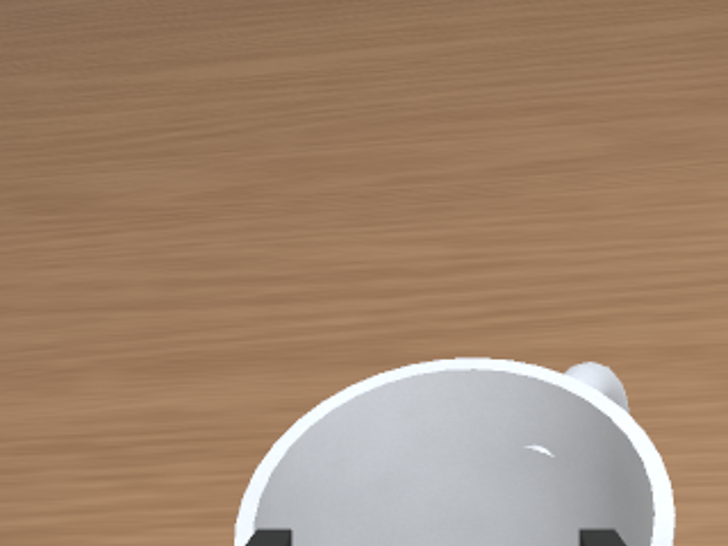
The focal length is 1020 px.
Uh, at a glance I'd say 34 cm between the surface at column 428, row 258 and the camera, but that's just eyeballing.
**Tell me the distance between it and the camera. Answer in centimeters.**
40.9

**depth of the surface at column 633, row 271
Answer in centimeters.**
38

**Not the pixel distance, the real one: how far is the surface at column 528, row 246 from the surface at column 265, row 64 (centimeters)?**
23.6

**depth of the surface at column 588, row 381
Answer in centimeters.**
19.9

